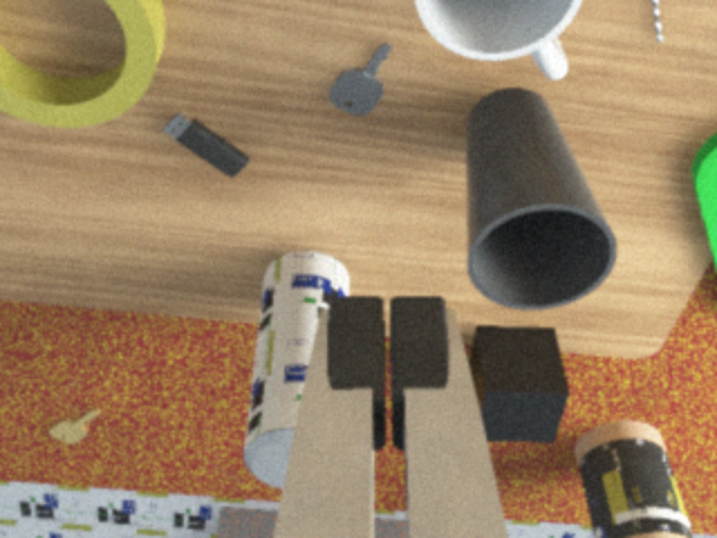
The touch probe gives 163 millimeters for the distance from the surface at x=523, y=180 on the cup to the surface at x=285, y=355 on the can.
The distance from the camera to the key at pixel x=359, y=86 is 429 millimeters.
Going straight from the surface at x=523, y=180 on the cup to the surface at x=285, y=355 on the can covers 163 millimeters.
